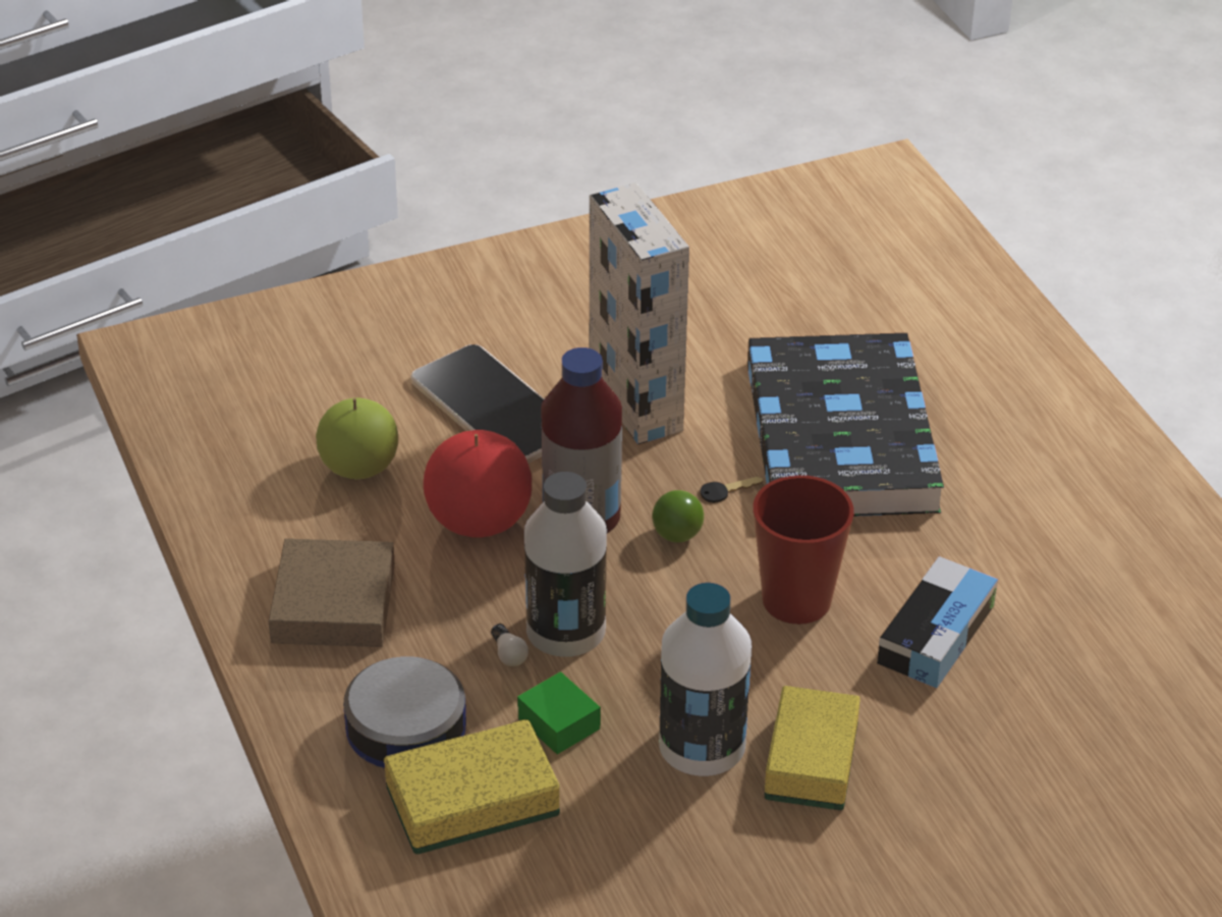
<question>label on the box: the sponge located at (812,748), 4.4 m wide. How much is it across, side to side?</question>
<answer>That 4.4 m doesn't fit this picture. I'd estimate 0.06 m.</answer>
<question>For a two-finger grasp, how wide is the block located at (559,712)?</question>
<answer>Just about 0.05 m.</answer>
